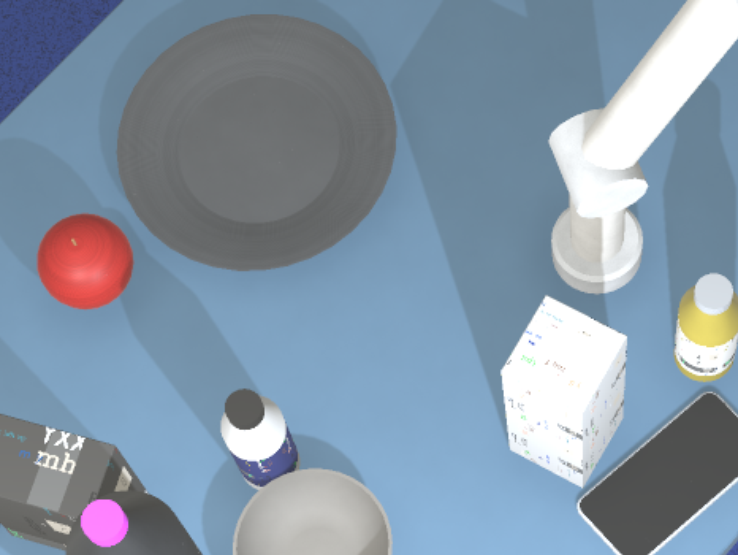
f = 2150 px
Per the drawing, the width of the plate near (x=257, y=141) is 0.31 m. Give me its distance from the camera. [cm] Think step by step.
Physical size = 31.0 cm, as given
Endpoints: (117, 142), (395, 142)
Size in the image = 395 - 117 = 278 px
Depth = focal length * physical size / size in the image = 2150 * 31.0 / 278 = 239.7 cm
